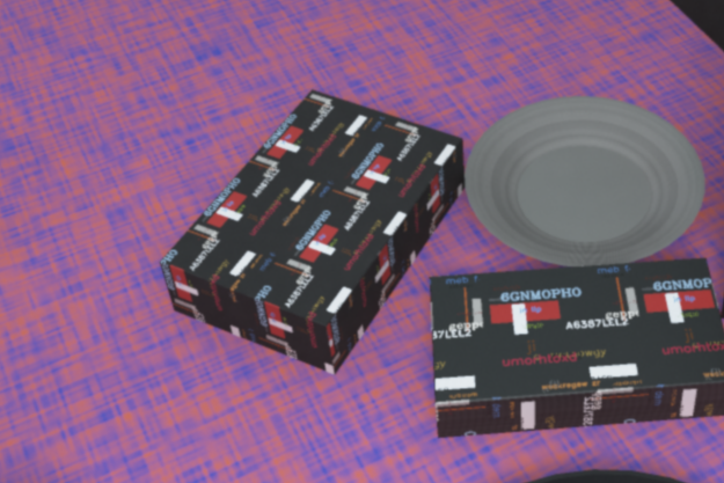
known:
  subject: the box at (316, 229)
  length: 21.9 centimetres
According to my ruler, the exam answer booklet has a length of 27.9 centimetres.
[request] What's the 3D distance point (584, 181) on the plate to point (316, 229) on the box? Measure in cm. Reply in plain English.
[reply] Straight line: 23.9 centimetres.
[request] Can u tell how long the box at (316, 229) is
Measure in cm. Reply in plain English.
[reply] The answer is 21.9 centimetres.
